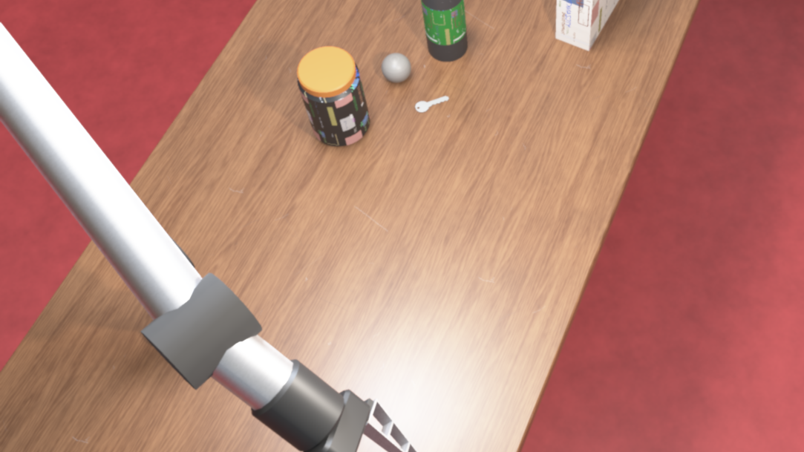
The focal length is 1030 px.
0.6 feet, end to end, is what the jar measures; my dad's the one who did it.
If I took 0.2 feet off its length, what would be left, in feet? 0.4
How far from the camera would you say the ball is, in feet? 6.2
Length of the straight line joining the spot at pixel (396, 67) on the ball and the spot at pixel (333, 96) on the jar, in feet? 0.6
